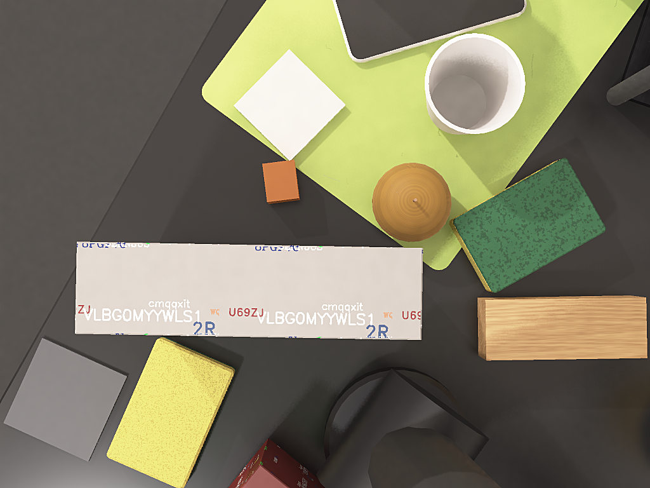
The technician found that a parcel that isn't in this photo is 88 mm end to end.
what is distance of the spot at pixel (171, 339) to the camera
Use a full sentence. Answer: Measured from the camera, the spot at pixel (171, 339) is 965 mm away.
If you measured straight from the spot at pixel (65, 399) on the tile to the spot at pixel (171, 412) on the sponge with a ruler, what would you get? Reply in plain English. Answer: Straight-line distance, the spot at pixel (65, 399) on the tile to the spot at pixel (171, 412) on the sponge: 93 mm.
